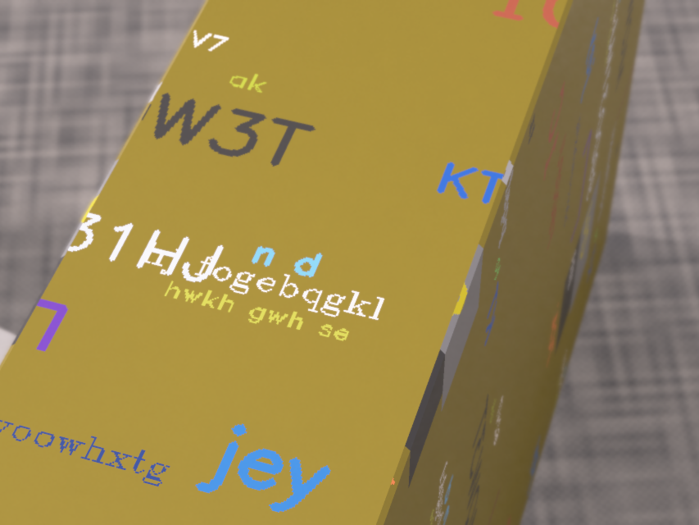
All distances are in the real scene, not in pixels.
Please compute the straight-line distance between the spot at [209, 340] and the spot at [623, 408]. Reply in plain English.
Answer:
Close to 252 millimetres.
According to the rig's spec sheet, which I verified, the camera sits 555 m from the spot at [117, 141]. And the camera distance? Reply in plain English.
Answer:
I think there's been a mix-up: it looks like 555 millimetres, not 555 m.
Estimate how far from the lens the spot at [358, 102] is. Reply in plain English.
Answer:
About 287 millimetres from the camera.
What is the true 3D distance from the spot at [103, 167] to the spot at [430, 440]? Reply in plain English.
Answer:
Around 303 millimetres, point to point.
